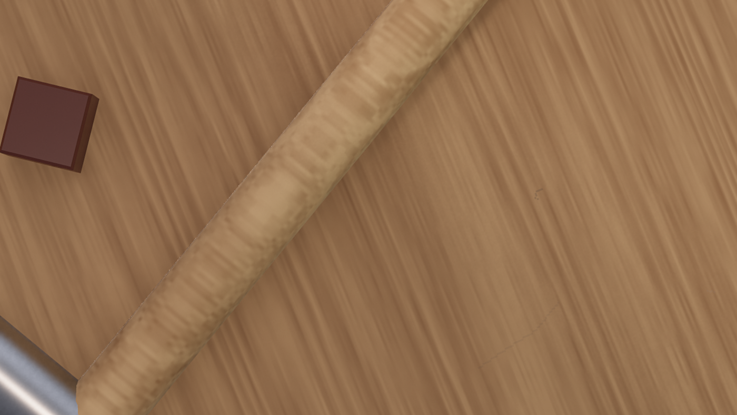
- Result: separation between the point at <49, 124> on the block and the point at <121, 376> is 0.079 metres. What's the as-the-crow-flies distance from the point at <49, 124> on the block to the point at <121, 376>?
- 0.079 metres
